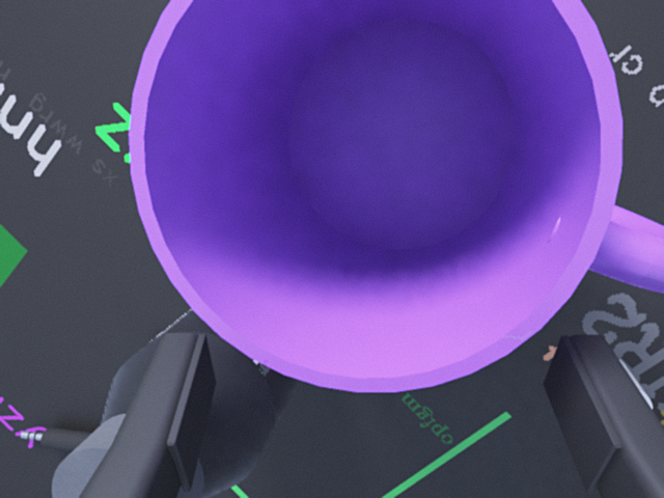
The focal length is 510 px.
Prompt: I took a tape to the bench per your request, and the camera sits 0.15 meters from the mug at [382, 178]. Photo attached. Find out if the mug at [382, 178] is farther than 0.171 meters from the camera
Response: no

